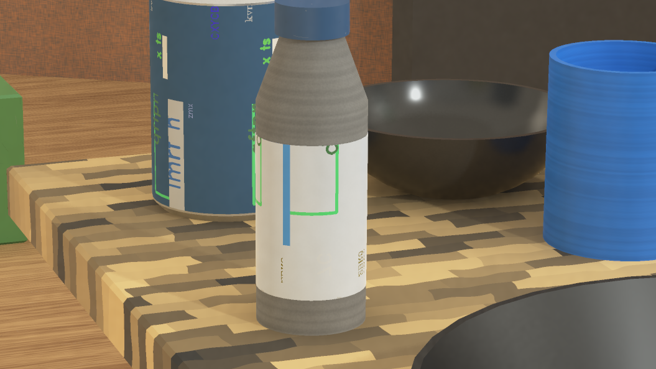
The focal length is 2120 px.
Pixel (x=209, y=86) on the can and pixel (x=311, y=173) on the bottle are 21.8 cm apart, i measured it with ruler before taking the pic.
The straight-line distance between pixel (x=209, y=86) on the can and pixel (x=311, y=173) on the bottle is 21.8 cm.
